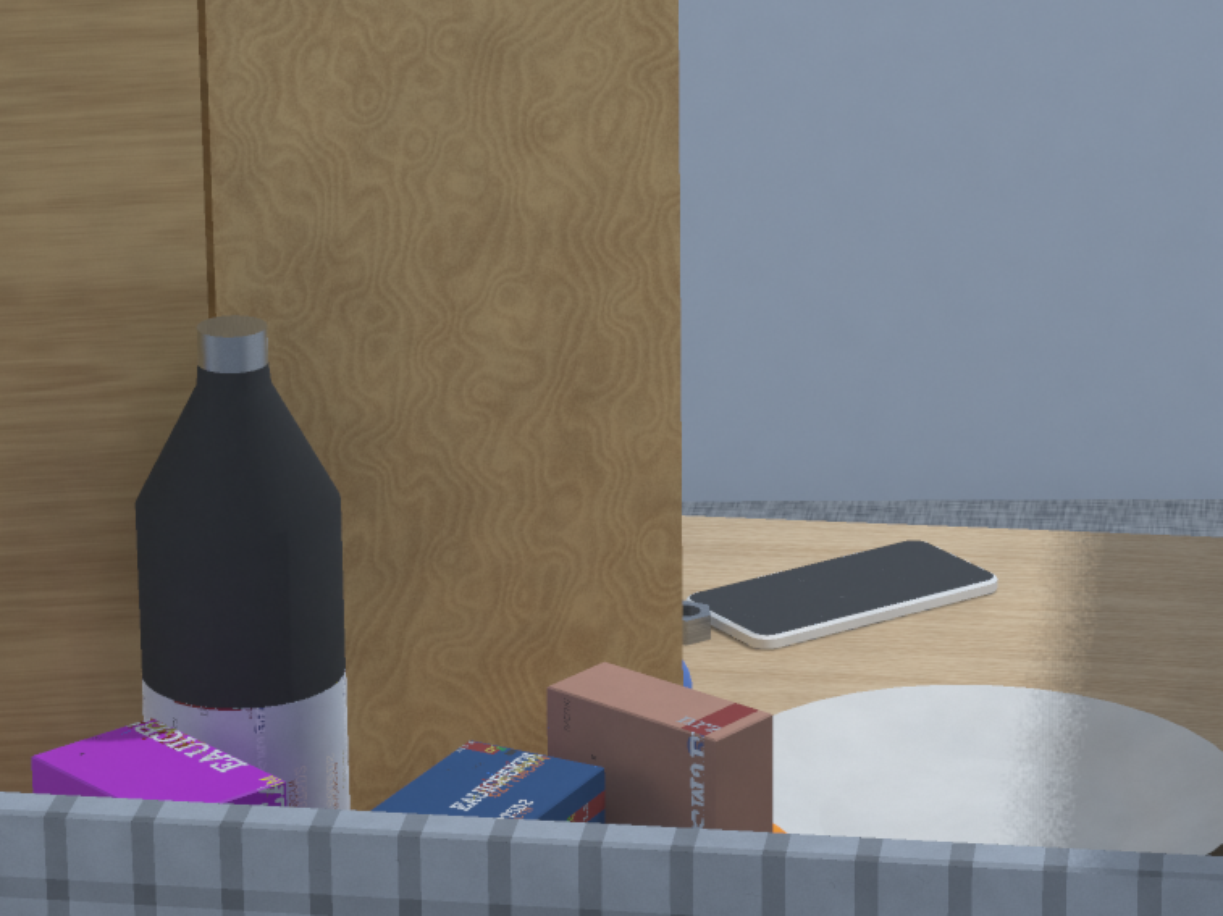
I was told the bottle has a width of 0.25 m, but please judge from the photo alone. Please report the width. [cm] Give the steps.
Depth ≈ 215.5 cm
Opposite edges: (137, 567), (342, 561)
Apparent size = sqrt((342 - 137)^2 + (567 - 561)^2) = 205 px
Focal length ≈ 5080 px
Actual size = depth * apparent size / focal length = 215.5 * 205 / 5080 = 8.7 cm
